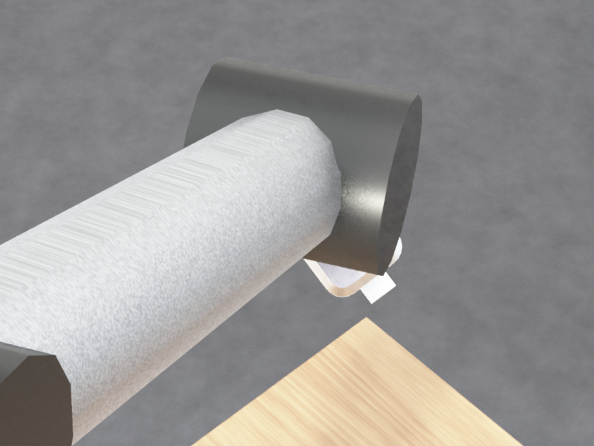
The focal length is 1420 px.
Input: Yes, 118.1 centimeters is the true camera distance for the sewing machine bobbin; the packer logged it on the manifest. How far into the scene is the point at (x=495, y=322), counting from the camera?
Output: Seen from the camera, the point at (x=495, y=322) lies at a depth of 233.1 centimeters.
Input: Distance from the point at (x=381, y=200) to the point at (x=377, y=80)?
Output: Measured point to point, the point at (x=377, y=80) and the point at (x=381, y=200) are 219.8 centimeters apart.
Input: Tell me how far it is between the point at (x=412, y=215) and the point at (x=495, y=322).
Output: Between the point at (x=412, y=215) and the point at (x=495, y=322), the distance is 27.3 centimeters.
